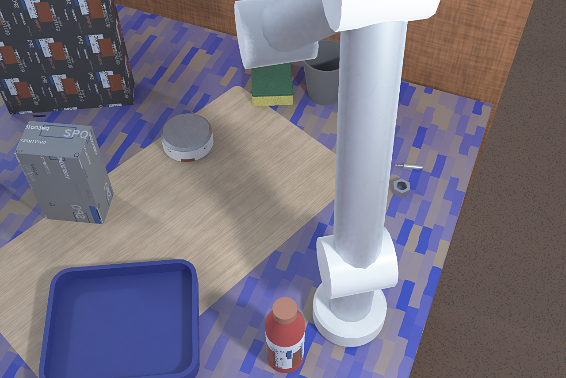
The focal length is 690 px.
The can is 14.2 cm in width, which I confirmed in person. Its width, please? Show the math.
Real span = 14.2 cm, as given
So the width is 14.2 cm.
